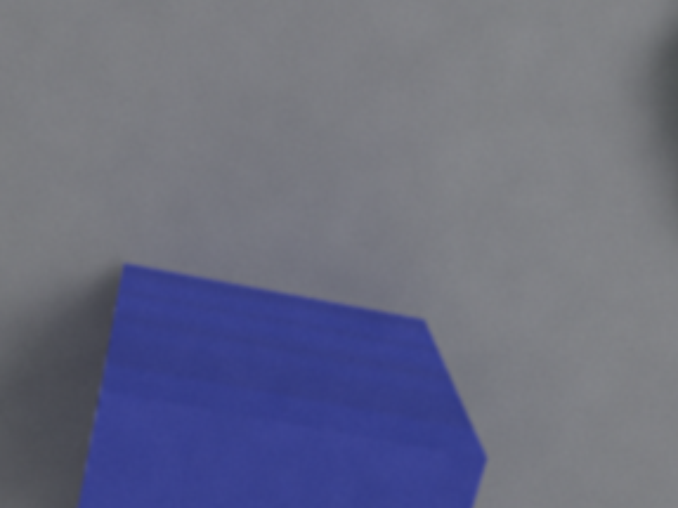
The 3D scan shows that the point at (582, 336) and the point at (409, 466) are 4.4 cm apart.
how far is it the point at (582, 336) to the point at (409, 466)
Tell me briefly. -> From the point at (582, 336) to the point at (409, 466) it is 4.4 cm.
